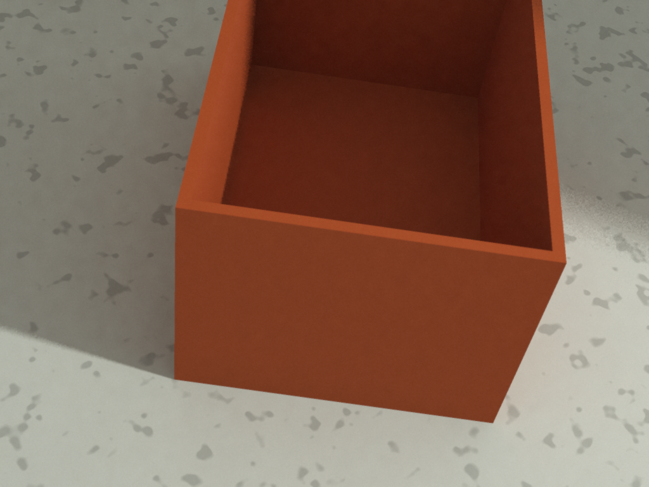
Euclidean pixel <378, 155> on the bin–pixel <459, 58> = 5.6 cm.
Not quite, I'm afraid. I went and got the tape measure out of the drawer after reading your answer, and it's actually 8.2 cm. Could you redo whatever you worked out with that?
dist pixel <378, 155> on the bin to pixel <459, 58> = 8.2 cm.
